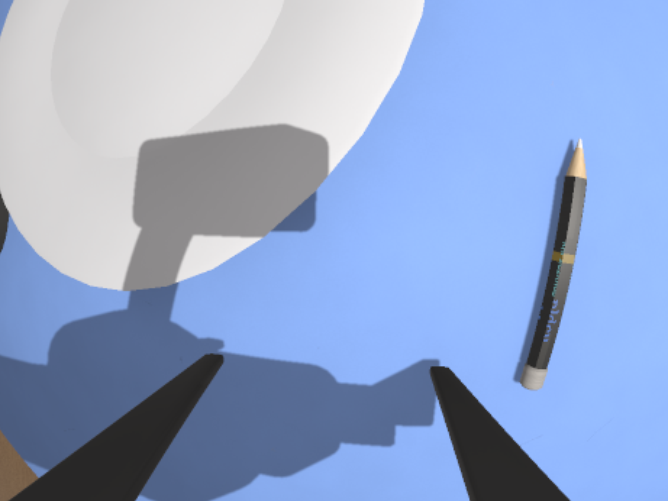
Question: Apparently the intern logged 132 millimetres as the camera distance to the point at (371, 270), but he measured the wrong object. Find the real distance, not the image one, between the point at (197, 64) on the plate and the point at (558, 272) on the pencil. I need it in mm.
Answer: 148 millimetres

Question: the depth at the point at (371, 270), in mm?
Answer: 122 millimetres

